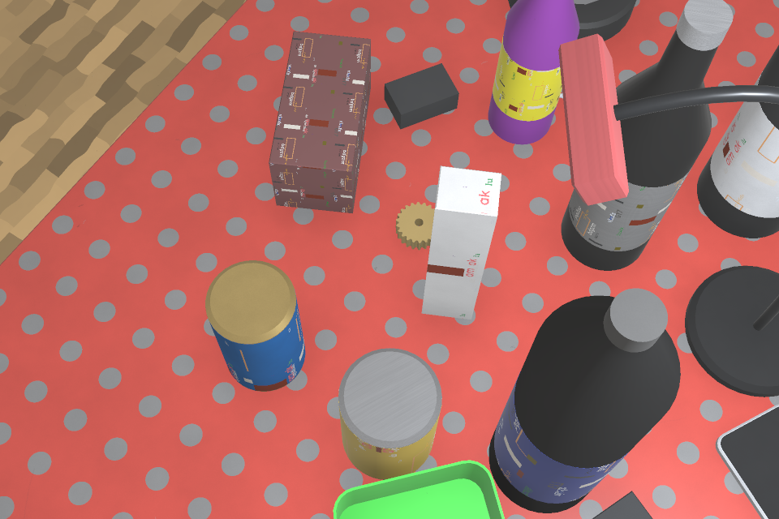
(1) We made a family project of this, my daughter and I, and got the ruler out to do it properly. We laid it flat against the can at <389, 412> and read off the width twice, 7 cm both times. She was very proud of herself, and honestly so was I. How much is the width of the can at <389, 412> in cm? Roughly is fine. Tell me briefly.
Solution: The answer is 7 cm.
